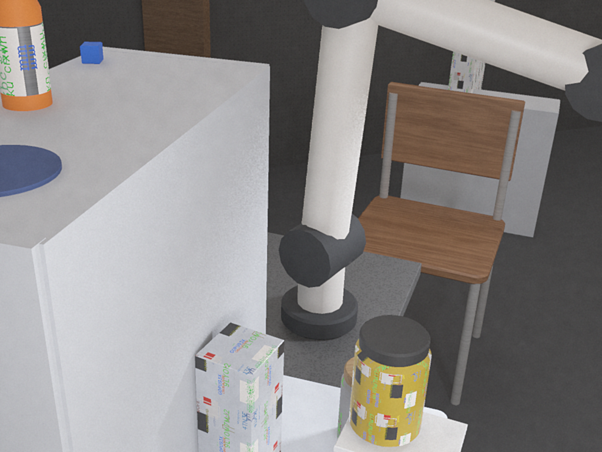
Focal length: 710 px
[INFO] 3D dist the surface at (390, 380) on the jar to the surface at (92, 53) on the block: 518 mm.
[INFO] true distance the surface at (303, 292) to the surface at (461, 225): 1223 mm.
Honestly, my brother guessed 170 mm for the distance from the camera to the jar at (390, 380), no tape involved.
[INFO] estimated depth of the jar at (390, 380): 658 mm.
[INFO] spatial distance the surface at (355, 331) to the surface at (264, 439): 378 mm.
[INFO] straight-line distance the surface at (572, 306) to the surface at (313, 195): 1961 mm.
